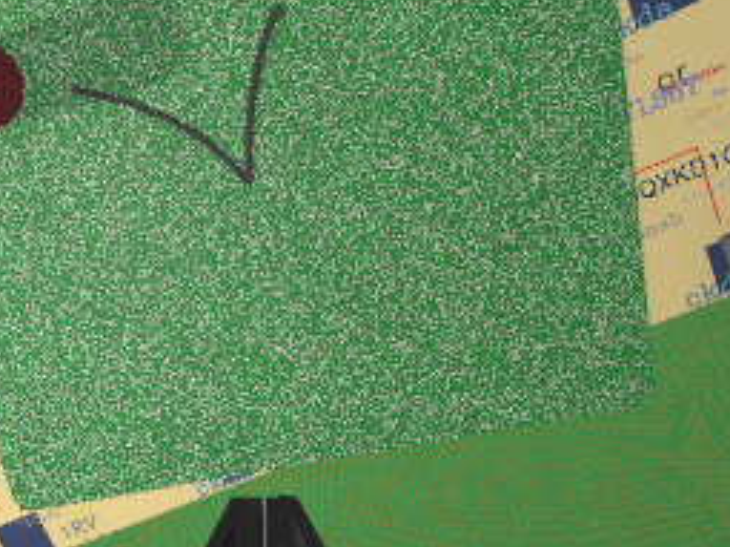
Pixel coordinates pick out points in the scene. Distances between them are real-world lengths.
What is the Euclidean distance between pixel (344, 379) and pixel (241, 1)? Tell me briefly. That's roughly 0.25m.
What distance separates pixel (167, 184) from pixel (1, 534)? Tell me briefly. Around 0.29m, point to point.
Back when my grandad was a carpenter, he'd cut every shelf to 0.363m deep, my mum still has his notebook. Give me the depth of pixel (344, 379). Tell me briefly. Pixel (344, 379) sits about 0.431m away.
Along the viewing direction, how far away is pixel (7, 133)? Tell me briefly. About 0.376m from the camera.
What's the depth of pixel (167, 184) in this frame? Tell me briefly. Its depth is about 0.394m.
